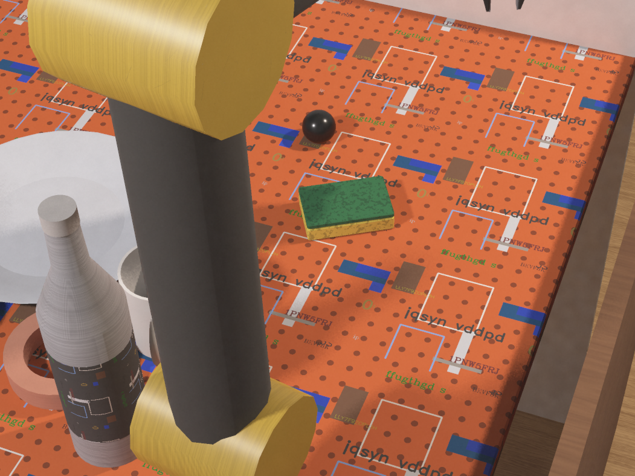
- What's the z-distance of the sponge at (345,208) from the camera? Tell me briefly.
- That's 137 centimeters.
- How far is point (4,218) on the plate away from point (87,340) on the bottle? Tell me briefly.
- Just about 40.6 centimeters.
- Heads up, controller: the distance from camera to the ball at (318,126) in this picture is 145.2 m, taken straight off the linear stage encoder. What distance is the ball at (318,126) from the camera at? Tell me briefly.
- It looks closer to 145.2 centimeters, so I'd double-check that 145.2 m.
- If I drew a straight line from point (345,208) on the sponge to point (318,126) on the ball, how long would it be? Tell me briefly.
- They're about 13 centimeters apart.
